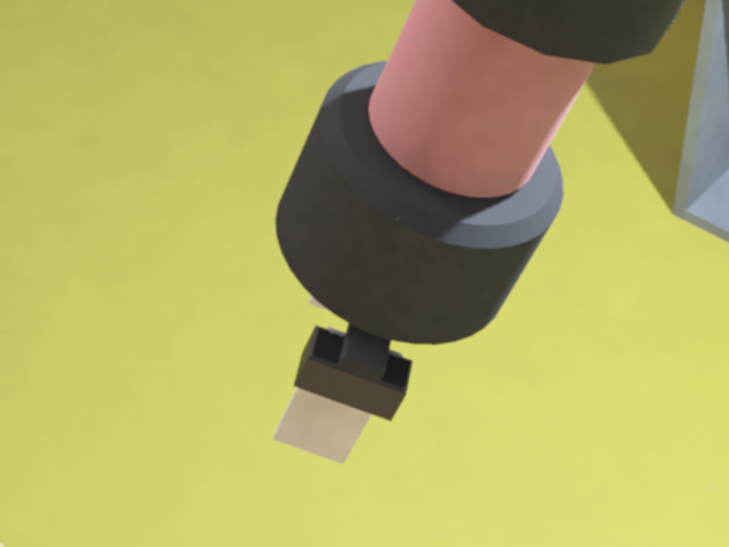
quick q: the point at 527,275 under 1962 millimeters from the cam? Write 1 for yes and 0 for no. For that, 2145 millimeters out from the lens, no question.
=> 0
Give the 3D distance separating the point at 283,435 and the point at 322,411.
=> around 23 millimeters
